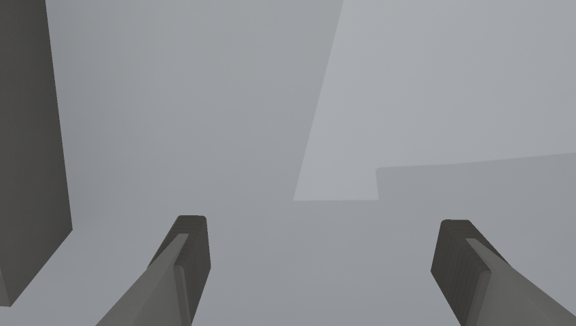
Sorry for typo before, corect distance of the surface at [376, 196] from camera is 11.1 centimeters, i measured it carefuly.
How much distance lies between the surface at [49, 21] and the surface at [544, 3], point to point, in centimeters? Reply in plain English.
It comes to 12.5 centimeters.
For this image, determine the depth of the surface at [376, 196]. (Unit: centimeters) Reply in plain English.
That's given as 11.1 centimeters.
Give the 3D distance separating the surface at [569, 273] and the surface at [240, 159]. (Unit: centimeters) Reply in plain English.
14 centimeters
